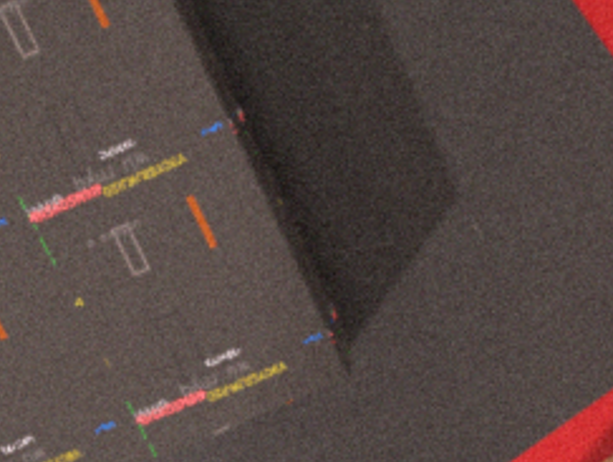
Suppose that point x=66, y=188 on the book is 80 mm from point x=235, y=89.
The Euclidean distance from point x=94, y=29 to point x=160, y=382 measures 140 mm.
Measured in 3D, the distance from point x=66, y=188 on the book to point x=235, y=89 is 80 mm.
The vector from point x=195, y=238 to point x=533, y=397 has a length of 166 mm.
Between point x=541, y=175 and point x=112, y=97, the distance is 177 mm.
